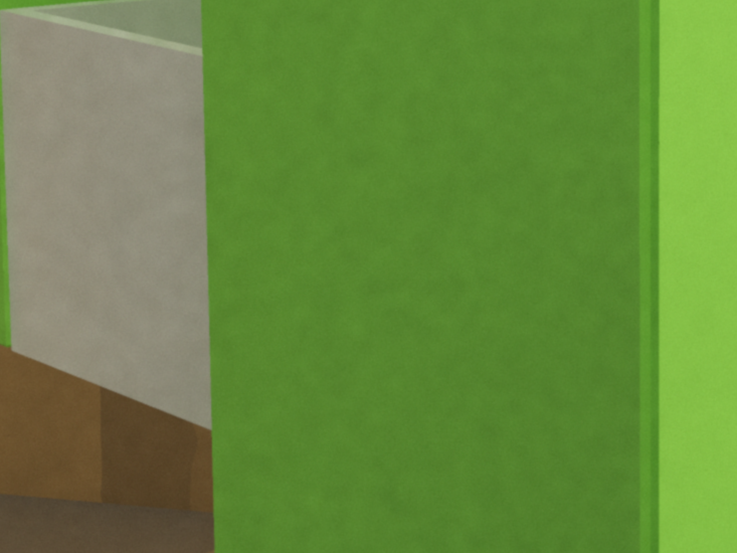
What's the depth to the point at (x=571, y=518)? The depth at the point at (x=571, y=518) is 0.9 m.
0.9 m.
